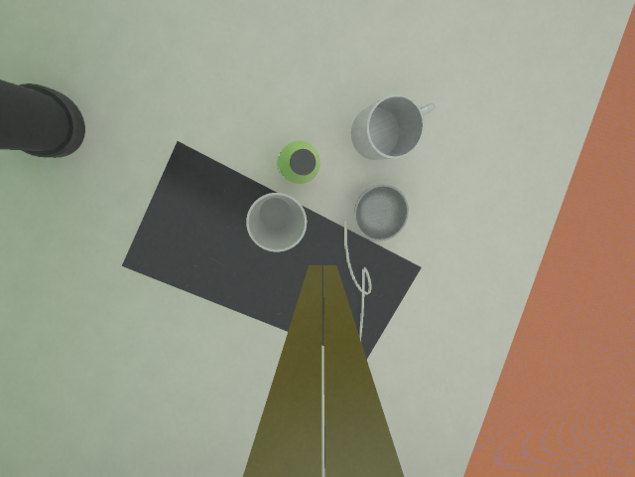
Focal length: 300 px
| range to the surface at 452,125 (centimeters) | 50 |
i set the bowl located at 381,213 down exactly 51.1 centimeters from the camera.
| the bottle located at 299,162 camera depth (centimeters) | 34.9 |
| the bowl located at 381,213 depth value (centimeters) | 51.1 |
